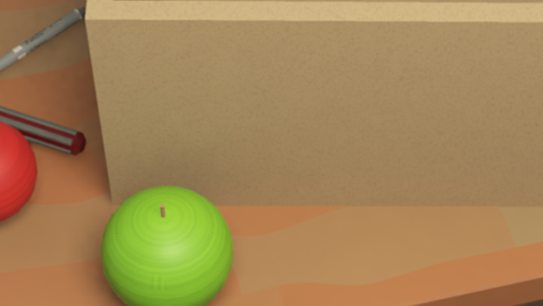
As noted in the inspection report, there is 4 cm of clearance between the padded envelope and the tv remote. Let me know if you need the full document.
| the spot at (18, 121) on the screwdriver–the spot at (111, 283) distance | 15 cm |
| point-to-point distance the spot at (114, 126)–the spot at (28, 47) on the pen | 16 cm |
